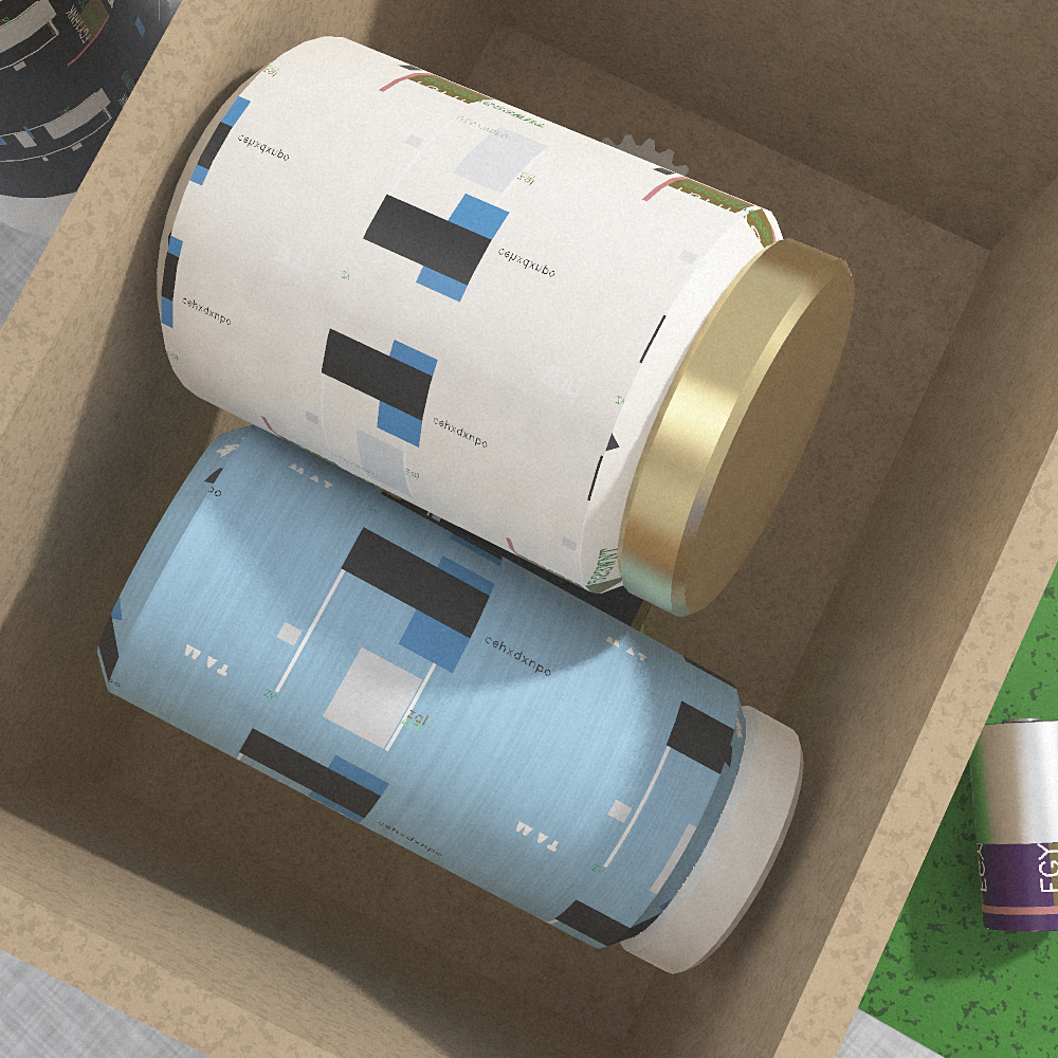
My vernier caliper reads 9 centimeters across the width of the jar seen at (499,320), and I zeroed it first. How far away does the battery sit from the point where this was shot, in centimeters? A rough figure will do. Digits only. 55
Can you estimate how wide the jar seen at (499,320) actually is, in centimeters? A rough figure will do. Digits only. 9
